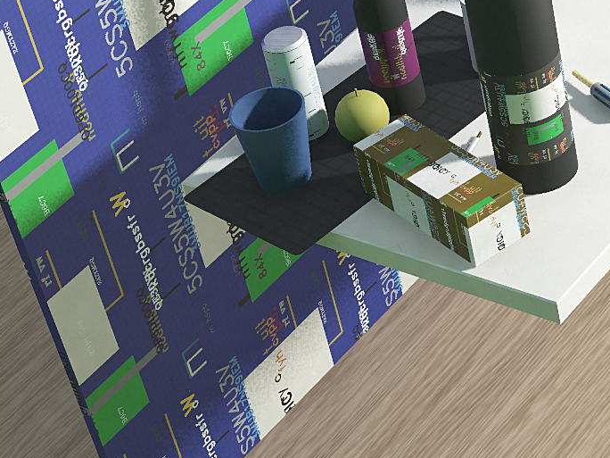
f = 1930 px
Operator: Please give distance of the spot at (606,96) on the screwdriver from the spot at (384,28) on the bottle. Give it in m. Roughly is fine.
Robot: 0.3
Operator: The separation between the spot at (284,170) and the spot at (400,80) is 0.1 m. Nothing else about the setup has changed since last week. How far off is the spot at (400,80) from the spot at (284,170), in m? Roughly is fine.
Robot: 0.1
